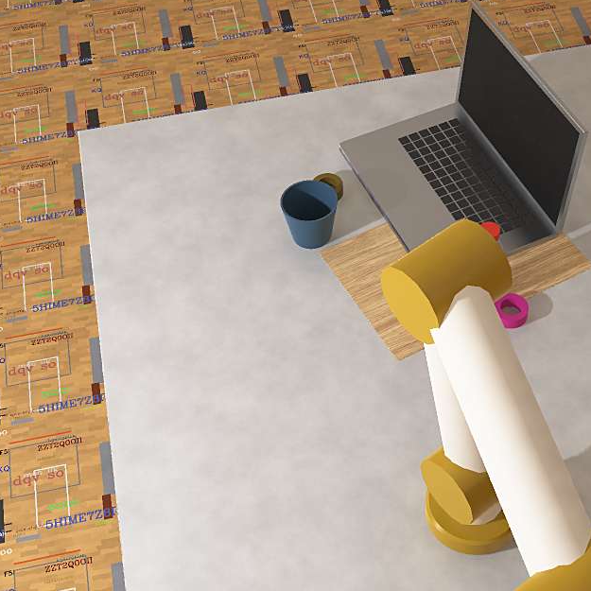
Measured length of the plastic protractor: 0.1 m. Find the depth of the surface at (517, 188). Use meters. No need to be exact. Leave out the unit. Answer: 1.9
